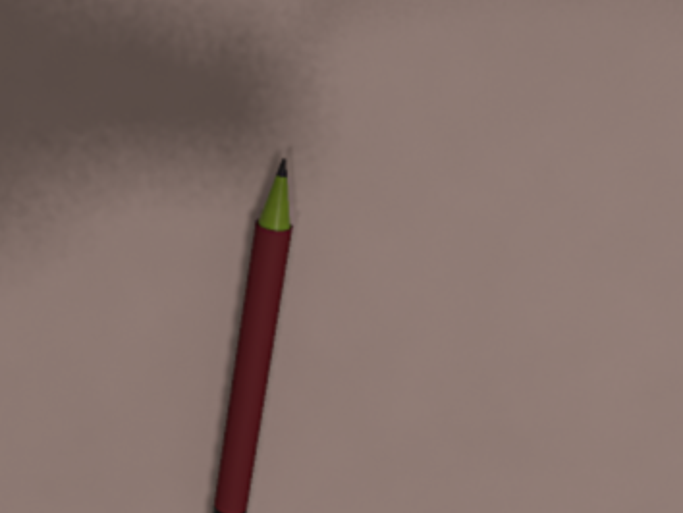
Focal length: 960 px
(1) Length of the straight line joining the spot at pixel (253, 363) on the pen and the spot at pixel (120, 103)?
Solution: Measured point to point, the spot at pixel (253, 363) on the pen and the spot at pixel (120, 103) are 2.9 inches apart.
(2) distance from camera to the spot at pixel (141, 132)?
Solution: In camera coordinates, the spot at pixel (141, 132) has a depth of 9 inches.
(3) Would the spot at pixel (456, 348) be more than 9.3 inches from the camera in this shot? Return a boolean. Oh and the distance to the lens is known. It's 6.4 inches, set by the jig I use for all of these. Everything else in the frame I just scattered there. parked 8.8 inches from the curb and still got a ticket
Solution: false
